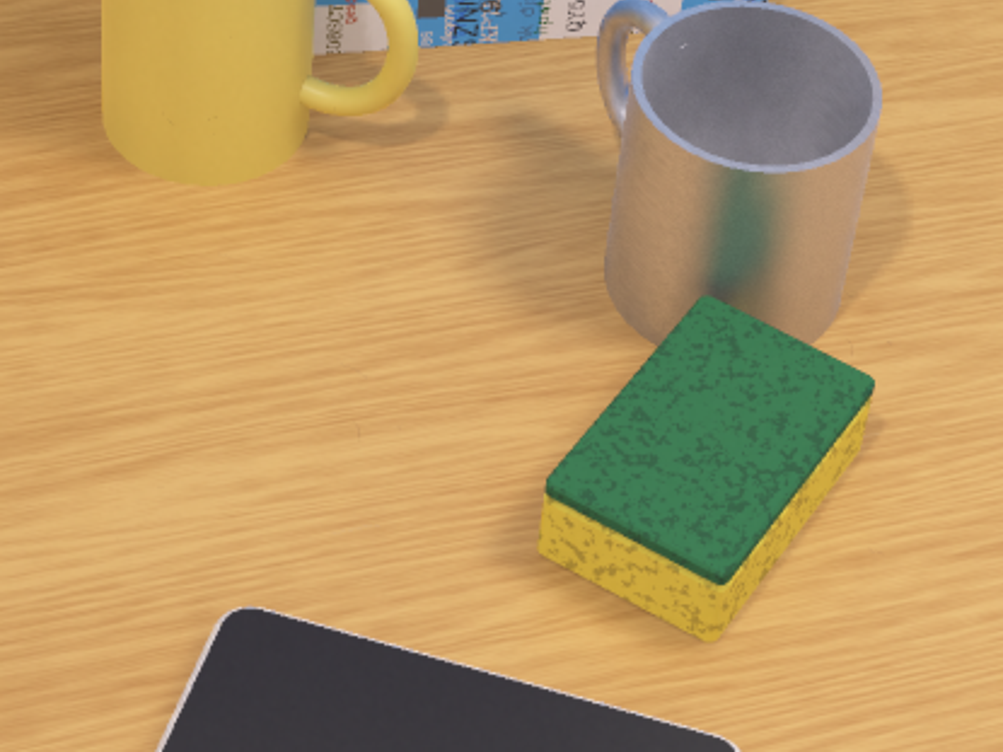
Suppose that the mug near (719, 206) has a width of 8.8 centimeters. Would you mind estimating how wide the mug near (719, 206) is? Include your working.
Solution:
Actual size ≈ 8.8 cm (given)
So the width is 8.8 cm.
